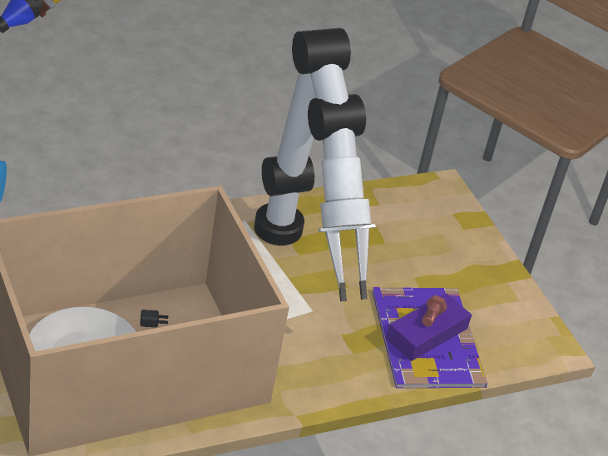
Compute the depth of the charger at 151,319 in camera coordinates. 2.2 m
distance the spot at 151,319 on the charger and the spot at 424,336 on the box 0.5 m
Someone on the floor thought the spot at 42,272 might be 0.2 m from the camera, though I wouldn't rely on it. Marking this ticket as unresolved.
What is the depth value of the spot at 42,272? 2.2 m
